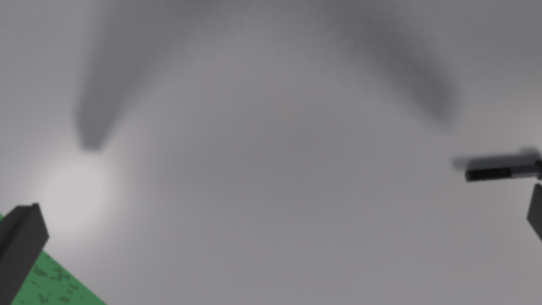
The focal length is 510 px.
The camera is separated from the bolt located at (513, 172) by 118 mm.
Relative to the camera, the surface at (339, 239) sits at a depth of 132 mm.
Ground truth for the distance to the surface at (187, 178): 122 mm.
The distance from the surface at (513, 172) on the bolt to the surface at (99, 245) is 101 mm.
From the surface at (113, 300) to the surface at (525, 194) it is 109 mm.
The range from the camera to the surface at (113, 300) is 141 mm.
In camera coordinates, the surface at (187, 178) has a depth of 122 mm.
